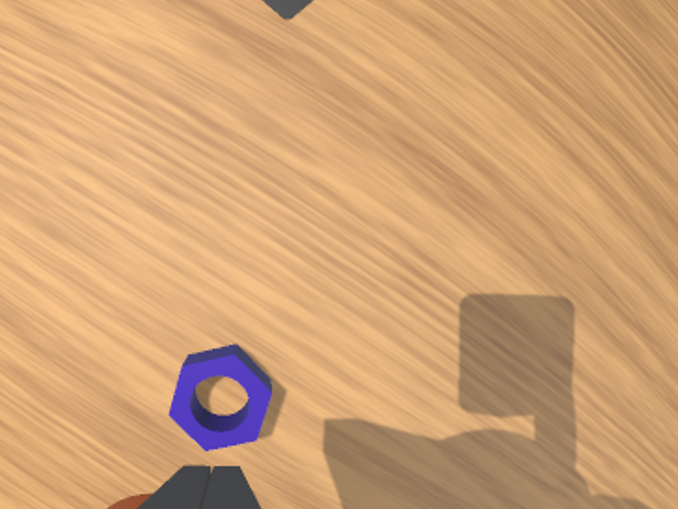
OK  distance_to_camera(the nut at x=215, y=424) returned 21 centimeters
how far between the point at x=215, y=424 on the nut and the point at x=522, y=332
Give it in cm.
~15.3 centimeters
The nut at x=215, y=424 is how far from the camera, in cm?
21 centimeters
